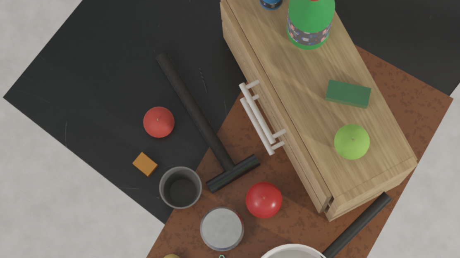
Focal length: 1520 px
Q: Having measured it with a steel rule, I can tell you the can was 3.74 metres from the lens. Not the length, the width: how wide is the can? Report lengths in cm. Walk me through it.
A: Depth = 374.0 cm (as stated)
Edges: (200, 228), (243, 228)
Span in pixels = 243 − 200 = 43 px
True span = depth × span in pixels / focal length = 374.0 × 43 / 1520 = 10.6 cm
